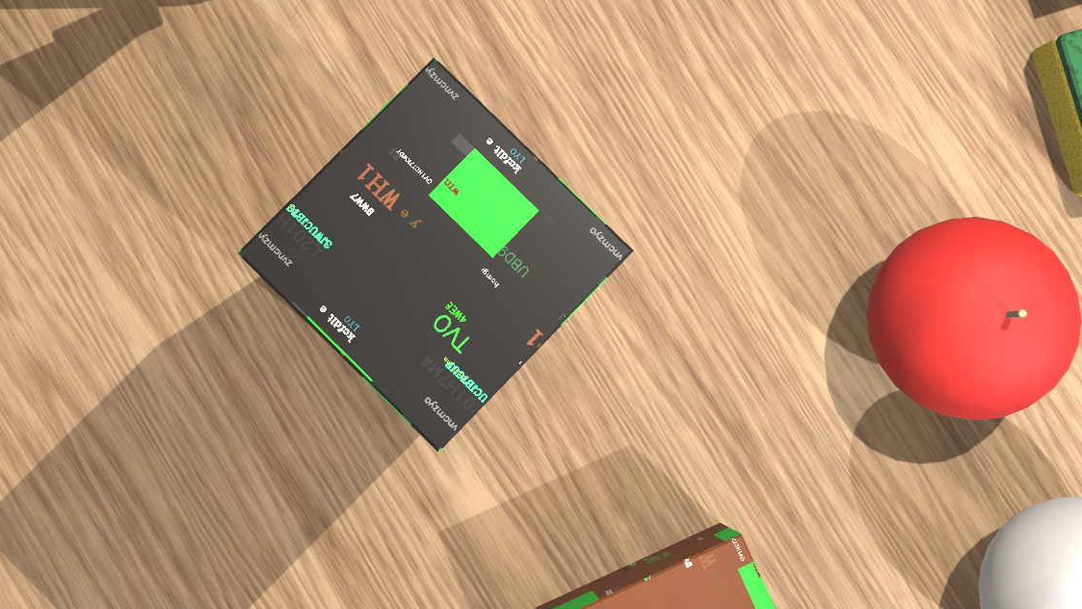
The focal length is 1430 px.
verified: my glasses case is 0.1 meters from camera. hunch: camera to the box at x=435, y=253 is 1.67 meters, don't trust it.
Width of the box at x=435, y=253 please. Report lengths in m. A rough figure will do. Maybe 0.07 meters.
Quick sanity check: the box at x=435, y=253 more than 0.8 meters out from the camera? No
